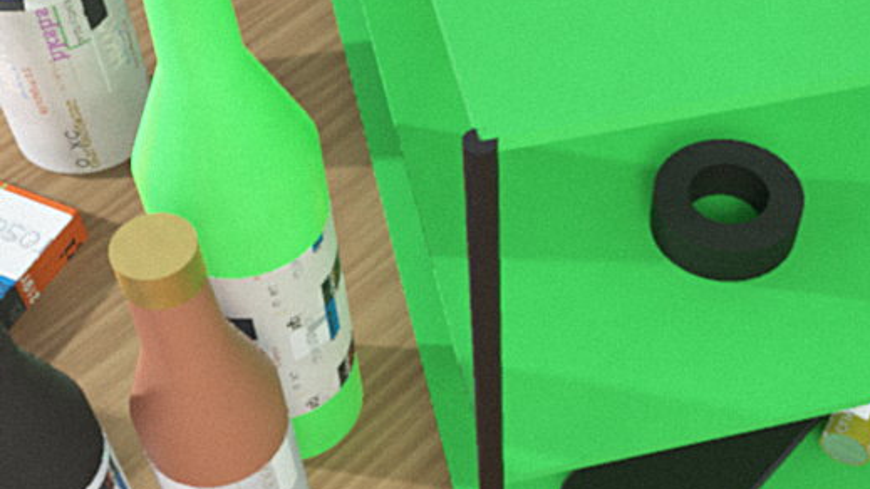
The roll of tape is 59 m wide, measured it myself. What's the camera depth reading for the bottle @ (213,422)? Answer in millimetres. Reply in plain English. It's 498 mm away.
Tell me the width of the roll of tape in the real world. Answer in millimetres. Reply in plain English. That 59 m doesn't fit this picture. I'd estimate 59 mm.
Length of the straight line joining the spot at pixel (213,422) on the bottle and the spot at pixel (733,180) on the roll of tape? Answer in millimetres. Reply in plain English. They're about 228 mm apart.
